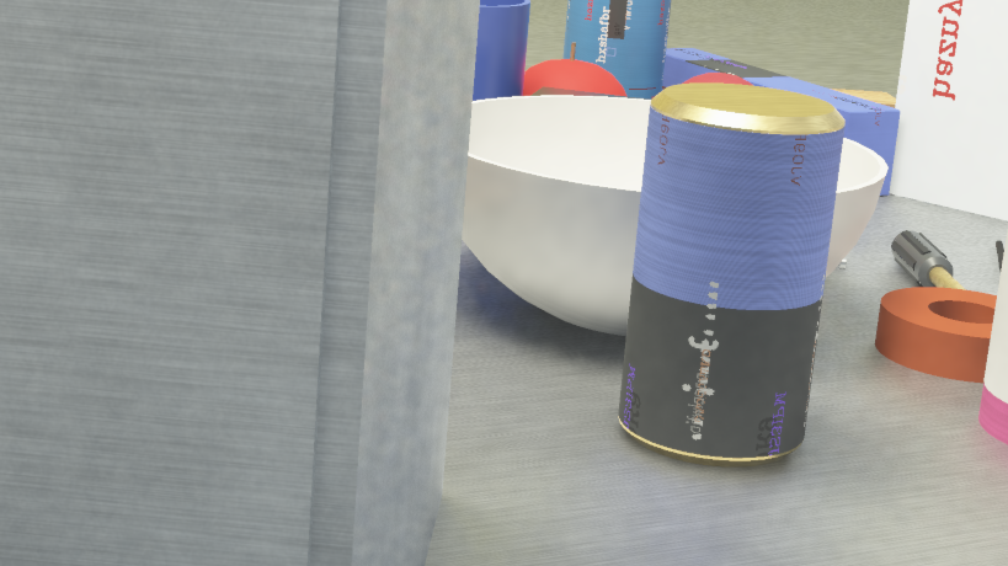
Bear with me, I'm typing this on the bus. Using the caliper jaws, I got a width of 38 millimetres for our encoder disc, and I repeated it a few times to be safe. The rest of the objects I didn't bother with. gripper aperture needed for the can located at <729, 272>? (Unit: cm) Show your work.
Depth ~ 61.9 cm
Endpoints: (634, 263), (823, 287)
Size in the image = sqrt((823 - 634)**2 + (287 - 263)**2) = 191 px
Focal length ~ 1820 px
True size = depth * size in the image / focal length = 61.9 * 191 / 1820 = 6.5 cm
